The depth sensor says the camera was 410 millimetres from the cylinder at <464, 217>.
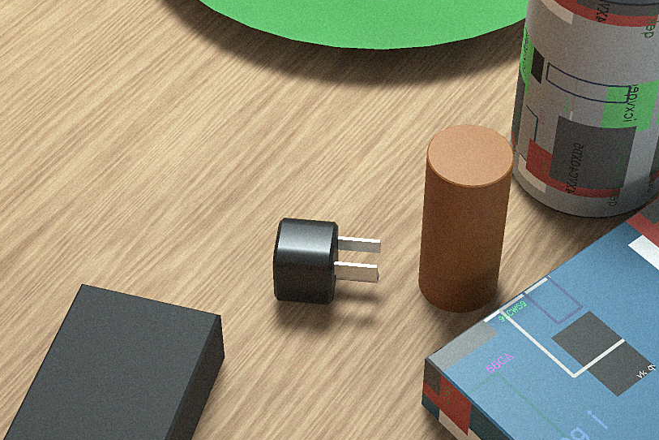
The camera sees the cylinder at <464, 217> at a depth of 410 millimetres.
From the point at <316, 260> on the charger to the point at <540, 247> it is 77 millimetres.
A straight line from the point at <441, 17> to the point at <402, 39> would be 22 millimetres long.
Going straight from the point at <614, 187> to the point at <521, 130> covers 34 millimetres.
